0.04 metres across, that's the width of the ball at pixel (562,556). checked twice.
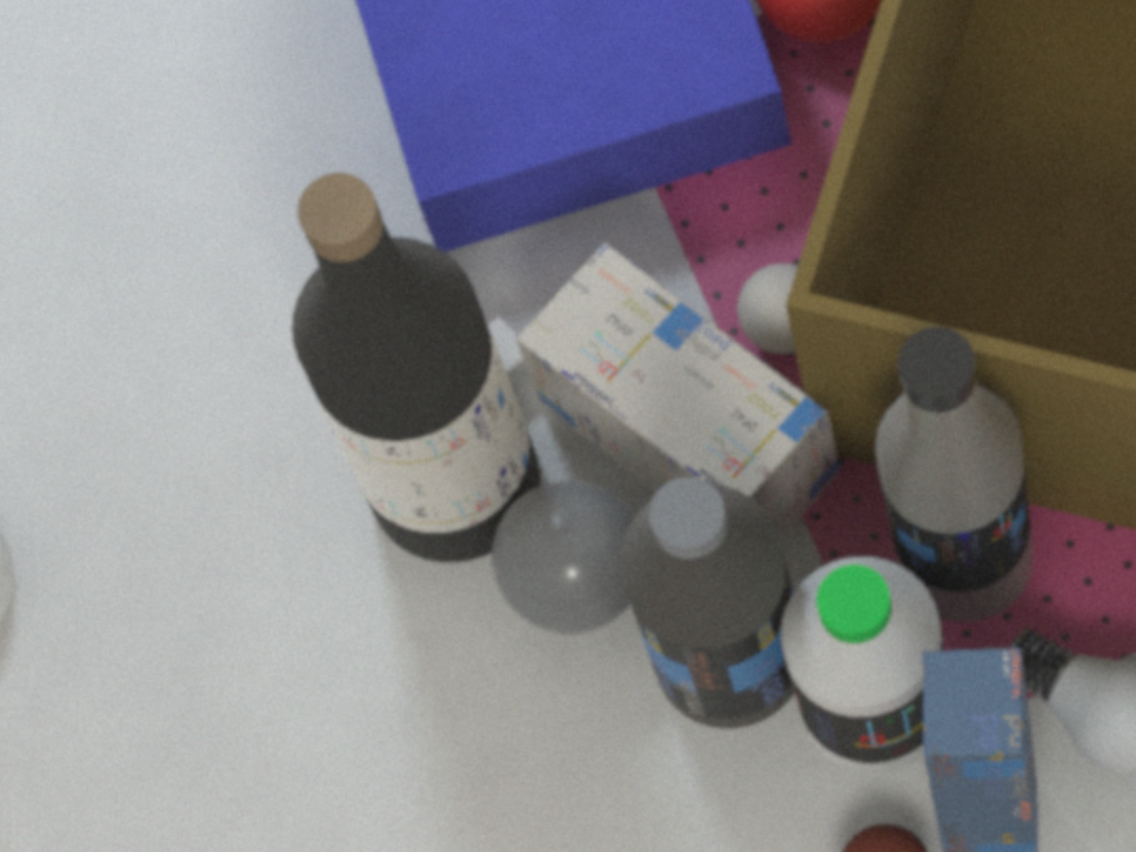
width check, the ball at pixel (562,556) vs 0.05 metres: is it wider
no
